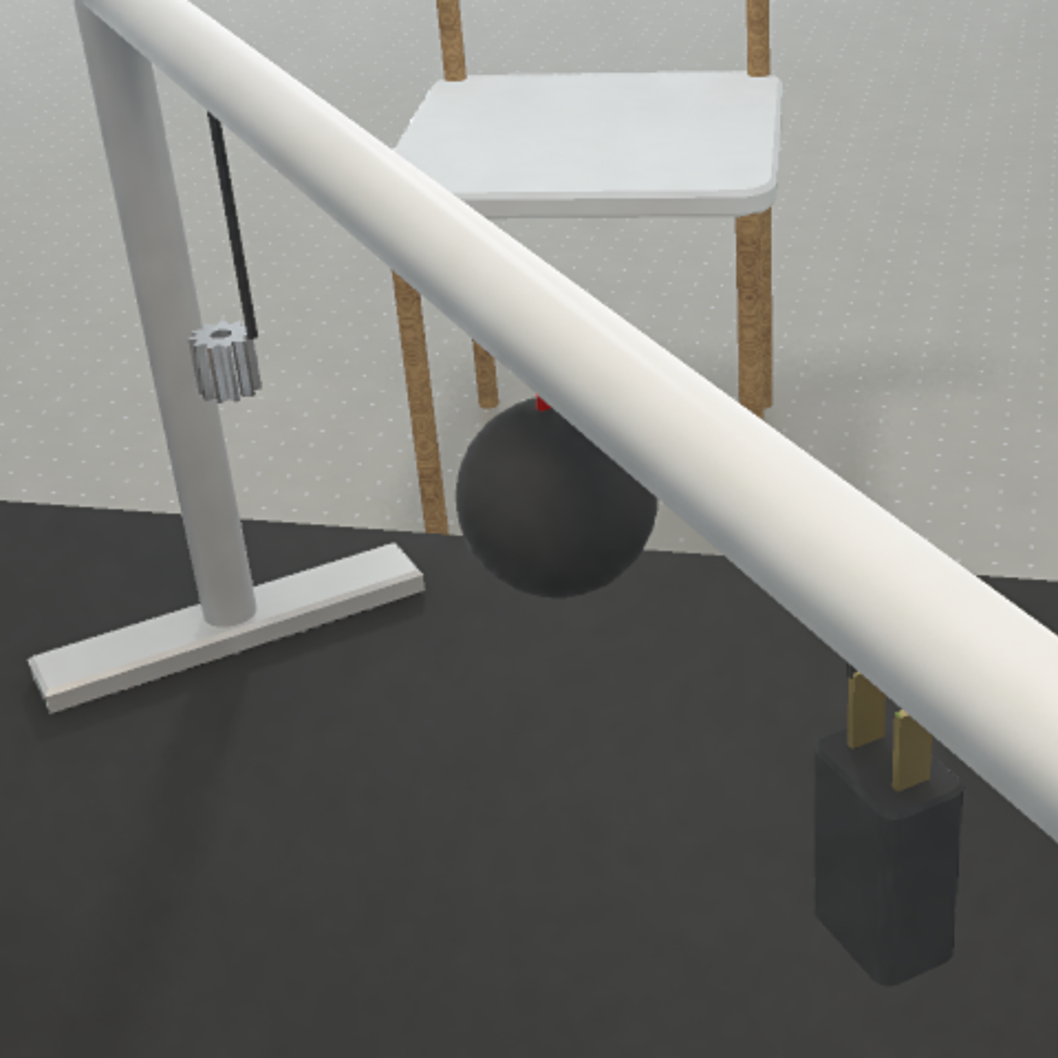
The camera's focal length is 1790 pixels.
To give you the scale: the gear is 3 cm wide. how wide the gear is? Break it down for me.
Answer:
True size = 3.0 cm (as stated)
So the width is 3.0 cm.
